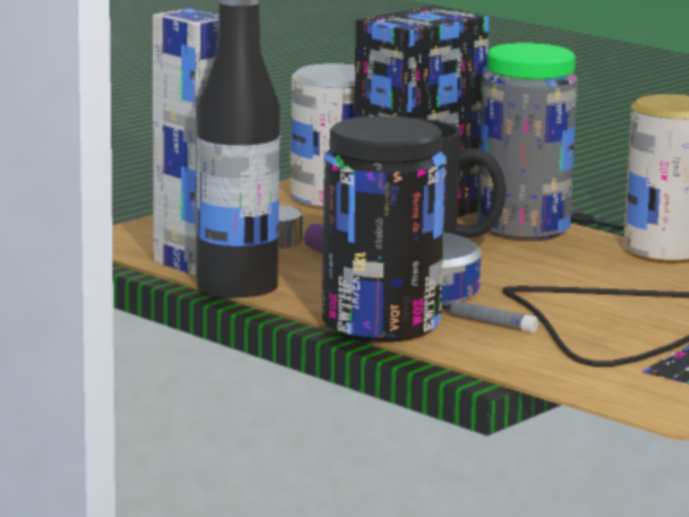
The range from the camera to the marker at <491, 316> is 5.3 feet.
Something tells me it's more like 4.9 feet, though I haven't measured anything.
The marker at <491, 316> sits 5.3 feet from the camera.
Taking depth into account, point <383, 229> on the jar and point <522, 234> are 0.9 feet apart.
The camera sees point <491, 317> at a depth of 5.3 feet.
